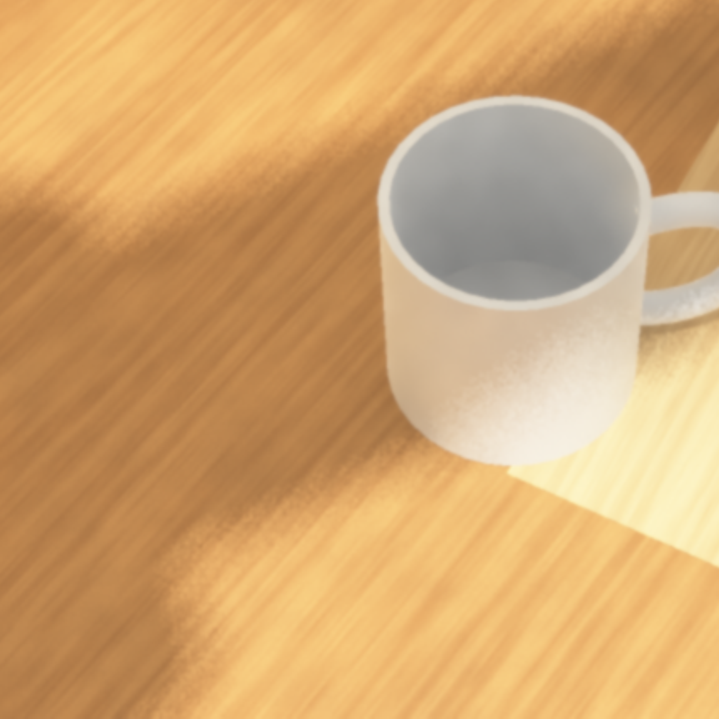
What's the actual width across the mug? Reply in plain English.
The mug measures 101mm across.
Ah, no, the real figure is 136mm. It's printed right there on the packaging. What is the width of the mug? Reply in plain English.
Measured across, the mug comes to 136mm.
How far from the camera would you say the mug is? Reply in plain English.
The camera sees the mug at a depth of 933mm.
